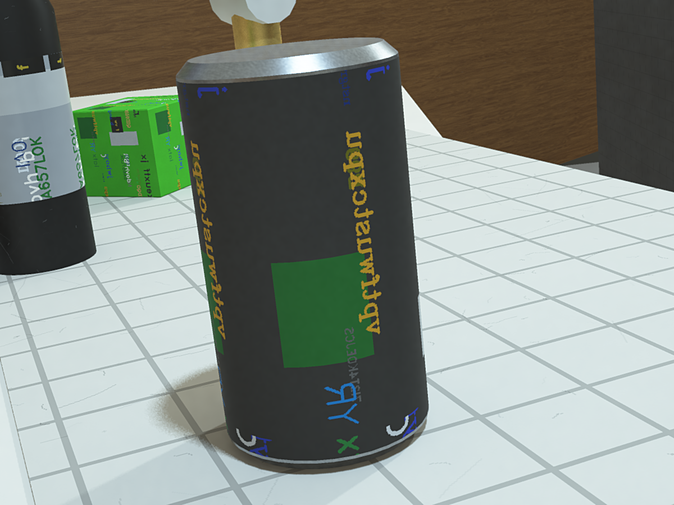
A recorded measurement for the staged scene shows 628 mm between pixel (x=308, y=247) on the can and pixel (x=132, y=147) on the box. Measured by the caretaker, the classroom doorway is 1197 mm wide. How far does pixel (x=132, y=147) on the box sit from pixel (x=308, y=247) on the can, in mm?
628 mm
